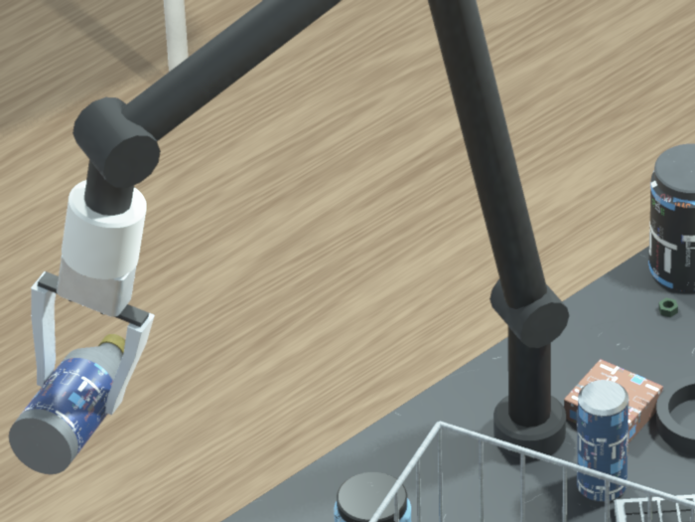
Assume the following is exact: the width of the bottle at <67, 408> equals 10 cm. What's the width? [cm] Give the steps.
True span ≈ 10.0 cm (as stated)
So the width is 10.0 cm.
